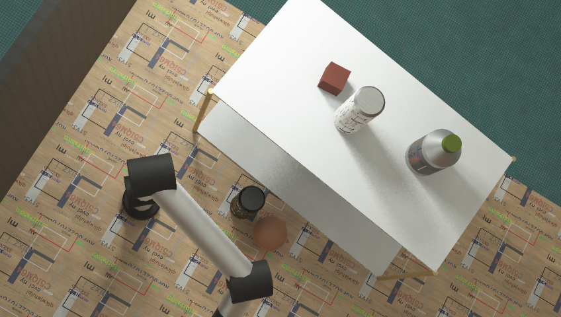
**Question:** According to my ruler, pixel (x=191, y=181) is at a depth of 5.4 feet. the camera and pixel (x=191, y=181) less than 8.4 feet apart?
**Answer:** yes

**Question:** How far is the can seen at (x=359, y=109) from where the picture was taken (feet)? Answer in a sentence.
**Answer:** The can seen at (x=359, y=109) sits 4.2 feet from the camera.

